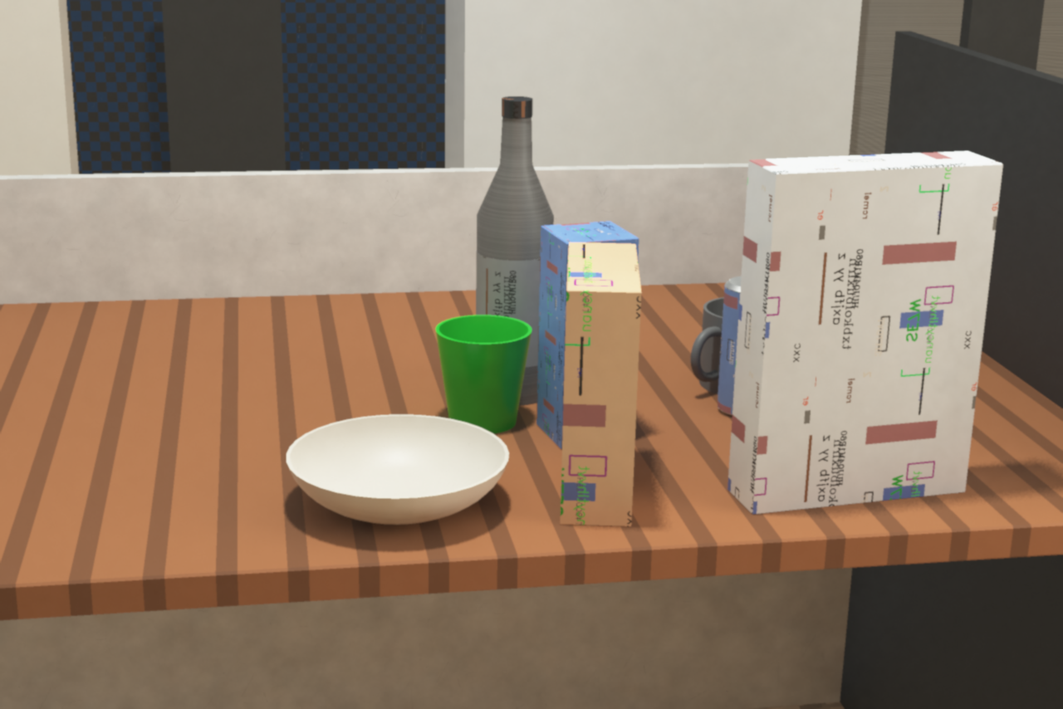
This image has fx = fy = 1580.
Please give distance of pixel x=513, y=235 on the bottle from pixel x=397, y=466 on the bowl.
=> About 0.27 meters.
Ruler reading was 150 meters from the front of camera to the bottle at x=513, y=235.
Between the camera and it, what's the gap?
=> 150 meters can't be right. It looks like about 1.52 meters.
